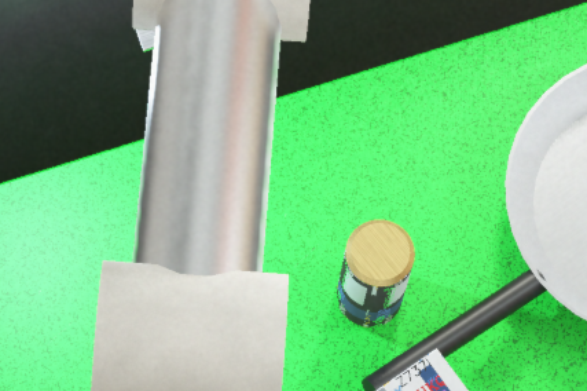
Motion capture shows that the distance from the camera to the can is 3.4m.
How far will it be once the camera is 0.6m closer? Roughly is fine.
2.8m.
